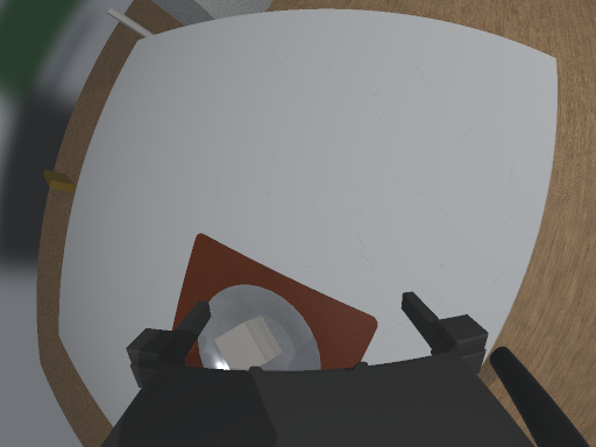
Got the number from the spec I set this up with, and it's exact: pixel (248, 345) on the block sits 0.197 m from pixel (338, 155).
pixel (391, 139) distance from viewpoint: 0.231 m
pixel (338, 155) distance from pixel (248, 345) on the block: 0.197 m
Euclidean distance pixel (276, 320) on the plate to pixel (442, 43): 0.338 m
